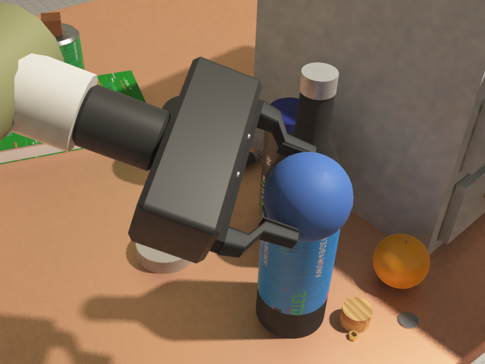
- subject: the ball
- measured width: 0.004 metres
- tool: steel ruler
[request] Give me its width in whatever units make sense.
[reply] I think there's been a mix-up: it looks like 0.064 metres, not 0.004 metres.
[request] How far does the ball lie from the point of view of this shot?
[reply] 0.425 metres
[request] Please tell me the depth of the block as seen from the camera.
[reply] 0.842 metres
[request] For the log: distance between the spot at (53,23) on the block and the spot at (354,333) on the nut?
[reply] 0.559 metres
